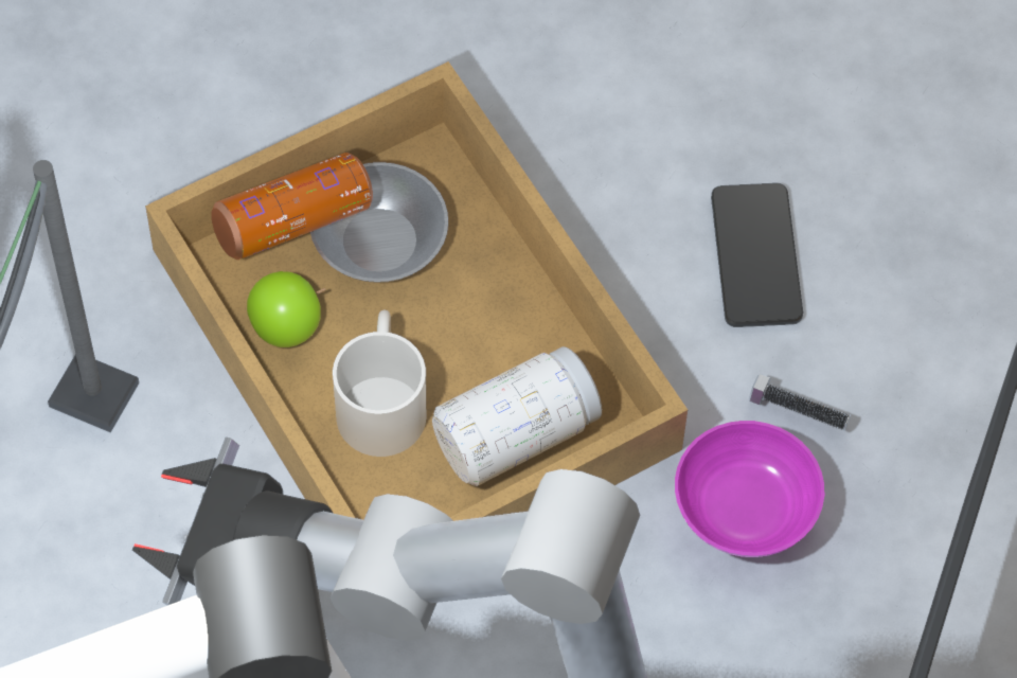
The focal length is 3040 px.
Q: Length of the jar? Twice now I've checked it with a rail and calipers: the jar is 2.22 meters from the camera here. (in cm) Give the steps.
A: Distance ≈ 222.0 cm (your figure)
Edge pixels: (443, 453), (590, 378)
Apparent size = √((590 - 443)² + (453 - 378)²) = 165 px
Physical size = distance × apparent size / focal length = 222.0 × 165 / 3040 = 12.0 cm
